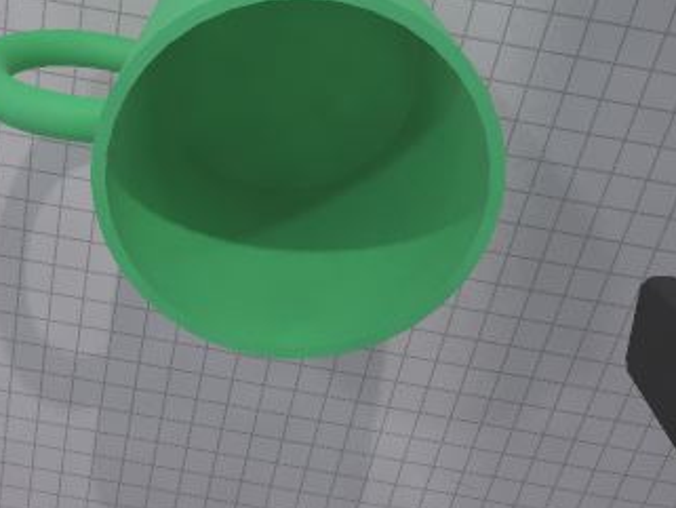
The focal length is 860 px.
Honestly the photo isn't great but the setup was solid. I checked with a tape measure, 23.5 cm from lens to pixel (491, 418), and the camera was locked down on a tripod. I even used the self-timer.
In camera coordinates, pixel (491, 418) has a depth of 23.5 cm.
